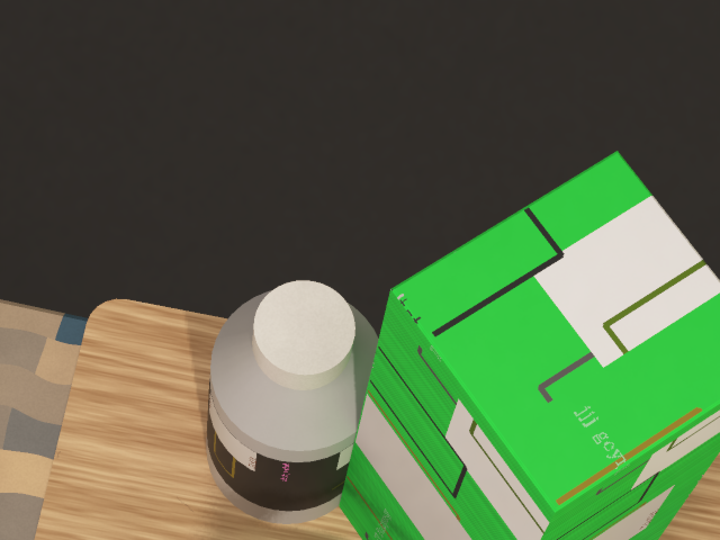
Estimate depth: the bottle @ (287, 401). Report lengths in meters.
0.678 m
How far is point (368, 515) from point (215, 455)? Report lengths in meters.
0.054 m
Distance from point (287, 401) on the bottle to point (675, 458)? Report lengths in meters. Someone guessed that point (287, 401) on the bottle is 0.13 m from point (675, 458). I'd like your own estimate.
0.125 m
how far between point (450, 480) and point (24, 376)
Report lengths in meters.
0.199 m
